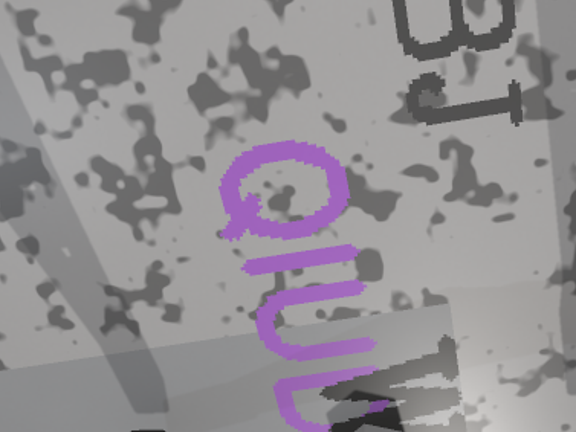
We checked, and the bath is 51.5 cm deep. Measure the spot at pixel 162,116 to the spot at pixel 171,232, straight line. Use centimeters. 1.9
